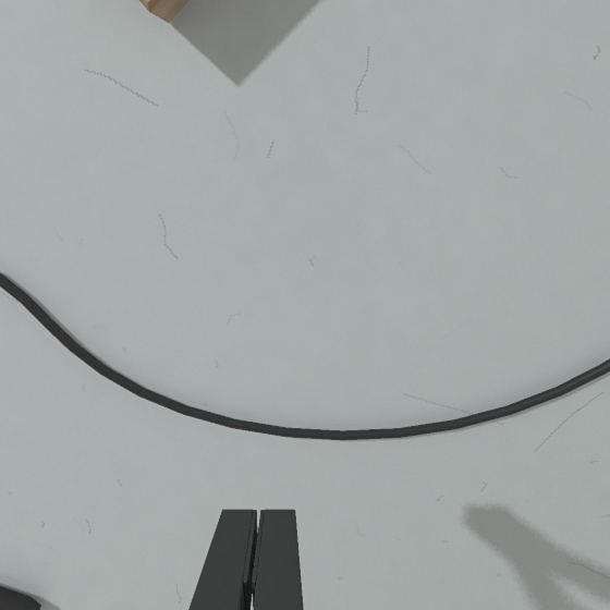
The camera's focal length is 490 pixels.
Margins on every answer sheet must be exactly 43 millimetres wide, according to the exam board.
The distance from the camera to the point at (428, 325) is 187 millimetres.
